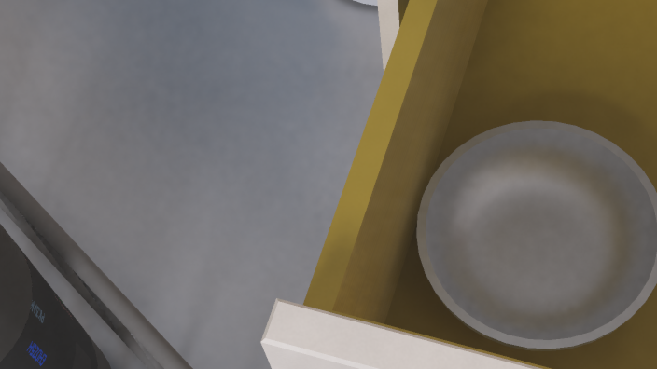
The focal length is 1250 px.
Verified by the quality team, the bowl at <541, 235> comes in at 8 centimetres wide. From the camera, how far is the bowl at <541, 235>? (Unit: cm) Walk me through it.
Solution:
True span ≈ 8.0 cm (your figure)
Edge pixels: (455, 149), (626, 320)
Span in pixels = √((626 - 455)² + (320 - 149)²) = 242 px
Depth = focal length × true span / span in pixels = 1250 × 8.0 / 242 = 41.3 cm
